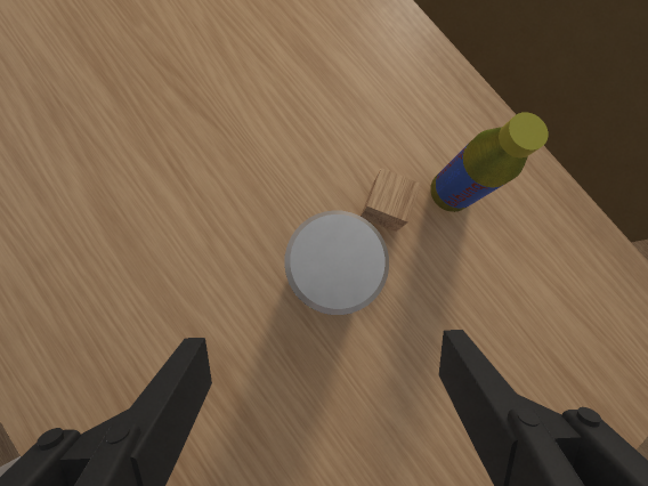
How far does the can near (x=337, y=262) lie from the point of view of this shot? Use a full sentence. The distance between the lens and the can near (x=337, y=262) is 8.7 inches.
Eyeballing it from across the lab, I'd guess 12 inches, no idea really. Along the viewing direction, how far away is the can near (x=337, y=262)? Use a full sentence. The distance between the lens and the can near (x=337, y=262) is 8.7 inches.
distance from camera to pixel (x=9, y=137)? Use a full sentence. The camera sees pixel (x=9, y=137) at a depth of 13.4 inches.
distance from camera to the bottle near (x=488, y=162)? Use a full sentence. The camera sees the bottle near (x=488, y=162) at a depth of 10 inches.
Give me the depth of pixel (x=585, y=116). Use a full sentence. The distance between the lens and pixel (x=585, y=116) is 23.6 inches.
